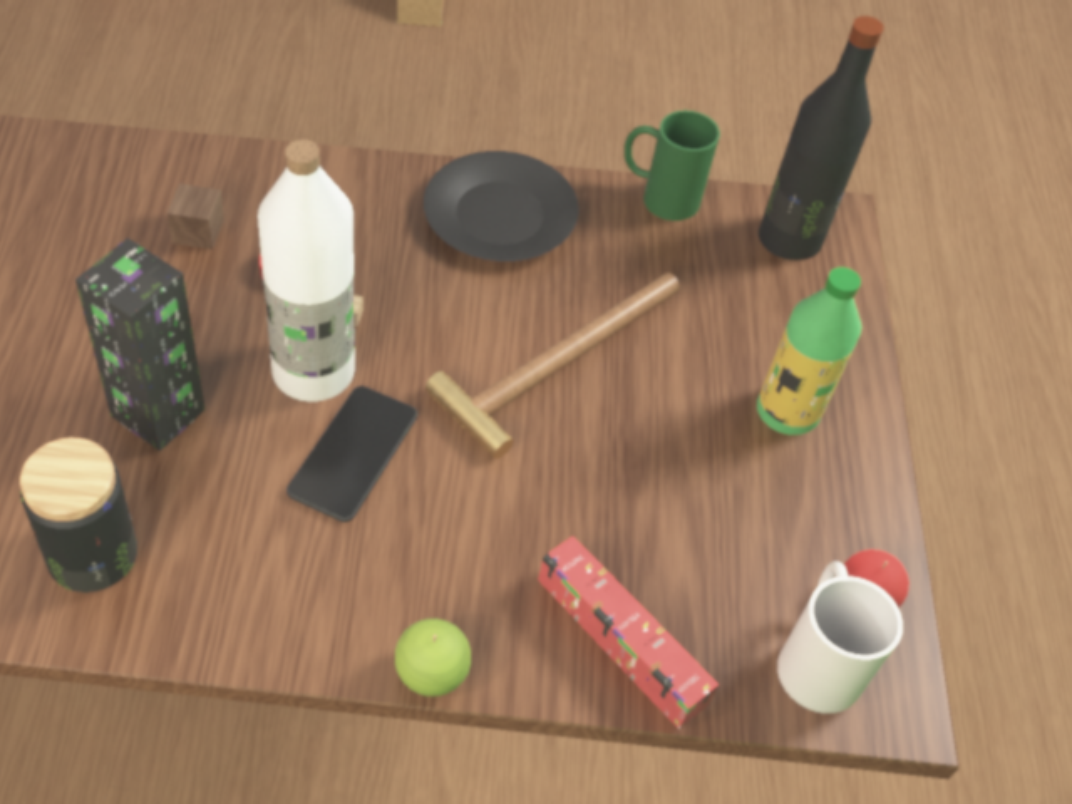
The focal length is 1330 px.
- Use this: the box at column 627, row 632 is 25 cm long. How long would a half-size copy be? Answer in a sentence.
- Going by the figure you gave, it's 12.5 cm.
